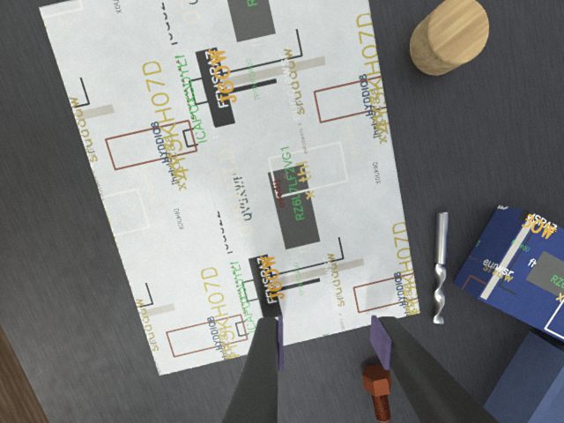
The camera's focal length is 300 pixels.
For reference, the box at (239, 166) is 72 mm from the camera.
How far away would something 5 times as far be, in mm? 360
